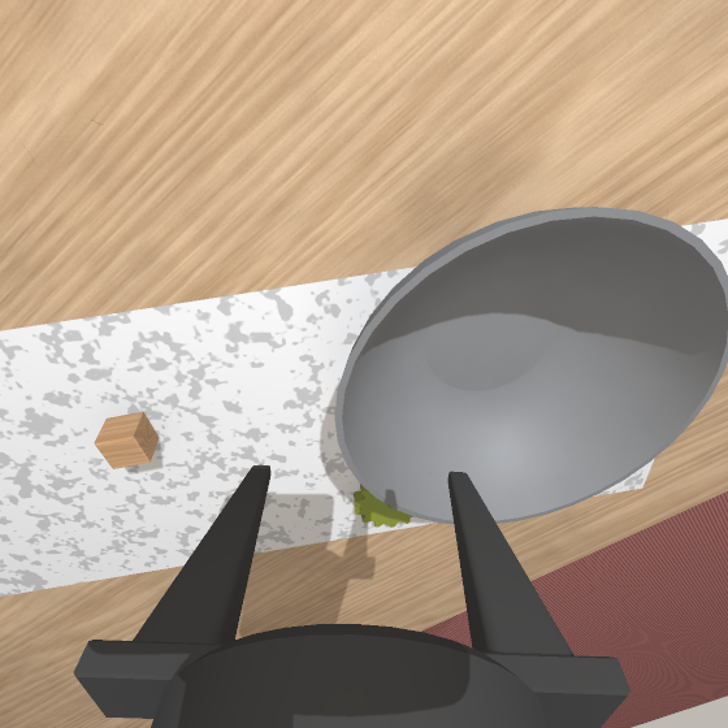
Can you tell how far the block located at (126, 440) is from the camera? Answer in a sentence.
Relative to the camera, the block located at (126, 440) sits at a depth of 0.223 m.
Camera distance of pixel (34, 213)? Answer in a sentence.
Seen from the camera, pixel (34, 213) lies at a depth of 0.177 m.
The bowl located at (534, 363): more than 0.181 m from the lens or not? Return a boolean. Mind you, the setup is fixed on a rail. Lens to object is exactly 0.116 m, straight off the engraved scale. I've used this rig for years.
False
